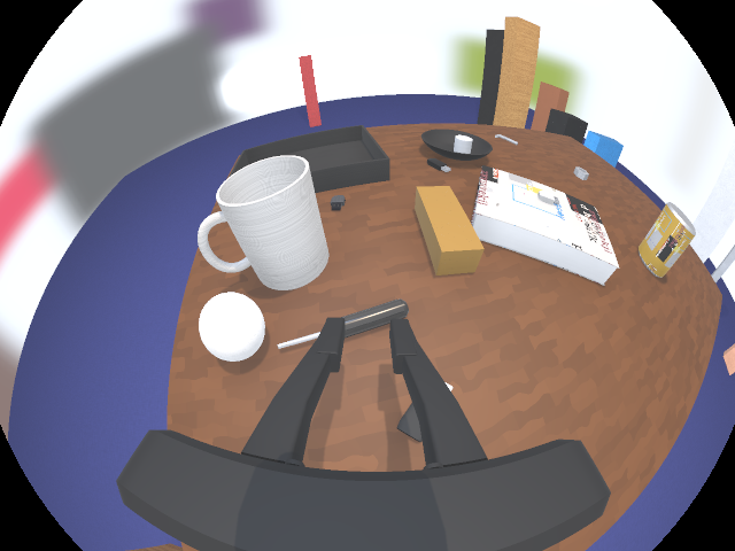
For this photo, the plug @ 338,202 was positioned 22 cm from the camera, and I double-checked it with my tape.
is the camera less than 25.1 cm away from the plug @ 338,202 Yes.
